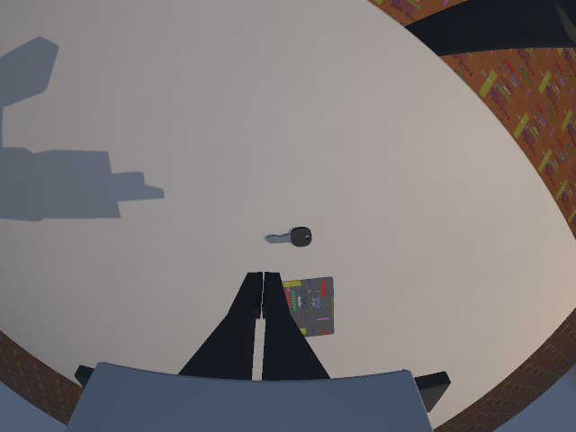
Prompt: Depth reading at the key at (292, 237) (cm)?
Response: 25.2

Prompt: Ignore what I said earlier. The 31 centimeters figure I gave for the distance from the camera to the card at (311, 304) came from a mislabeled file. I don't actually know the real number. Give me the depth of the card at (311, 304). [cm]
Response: 28.9

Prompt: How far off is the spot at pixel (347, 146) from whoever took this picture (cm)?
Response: 22.2

